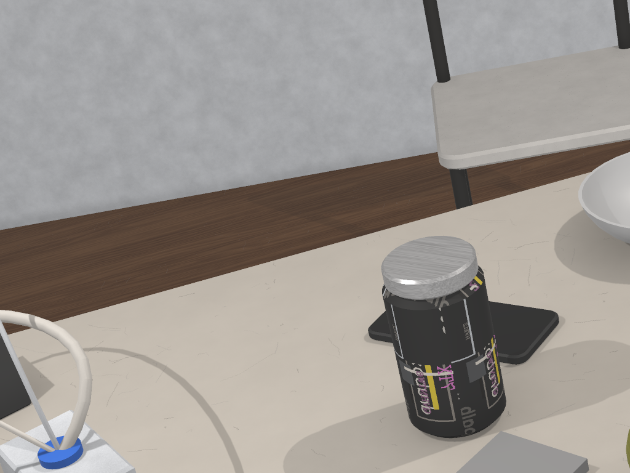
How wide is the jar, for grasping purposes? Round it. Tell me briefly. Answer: Probably around 0.07 metres.
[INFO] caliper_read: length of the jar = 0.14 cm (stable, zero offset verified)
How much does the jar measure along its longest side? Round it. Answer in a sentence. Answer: It looks closer to 0.14 metres, so I'd double-check that 0.14 cm.
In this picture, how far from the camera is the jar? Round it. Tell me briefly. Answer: Estimated at 0.94 metres.
